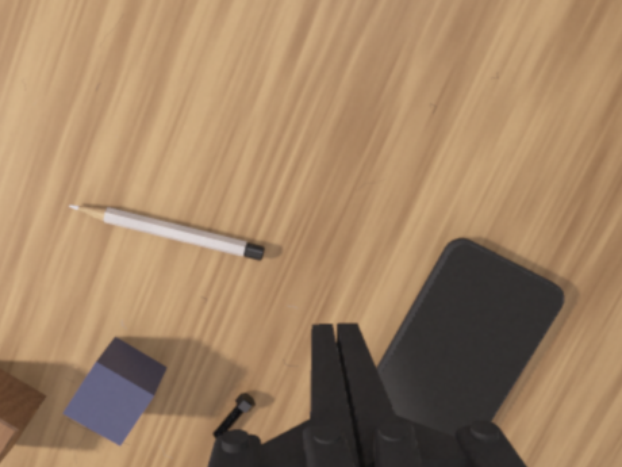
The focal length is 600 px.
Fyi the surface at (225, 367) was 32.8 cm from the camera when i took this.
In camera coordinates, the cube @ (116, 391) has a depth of 29.3 cm.
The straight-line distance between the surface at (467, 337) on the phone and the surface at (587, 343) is 7 cm.
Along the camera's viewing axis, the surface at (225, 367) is 32.8 cm out.
